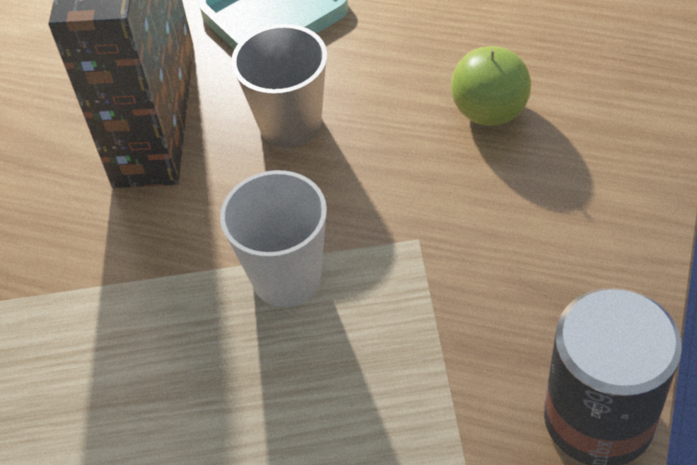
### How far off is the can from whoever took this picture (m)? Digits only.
0.64

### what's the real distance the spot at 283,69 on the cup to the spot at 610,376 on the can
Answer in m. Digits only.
0.4

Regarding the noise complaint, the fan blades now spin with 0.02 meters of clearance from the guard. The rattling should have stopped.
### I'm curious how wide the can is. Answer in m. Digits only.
0.07

